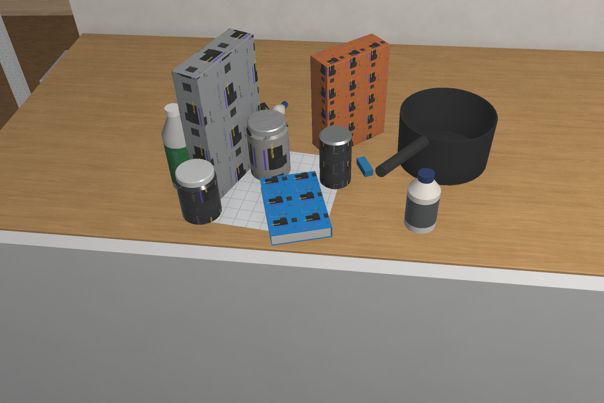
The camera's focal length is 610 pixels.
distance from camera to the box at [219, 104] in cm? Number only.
115.4

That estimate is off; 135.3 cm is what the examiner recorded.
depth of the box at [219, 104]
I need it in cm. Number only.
135.3

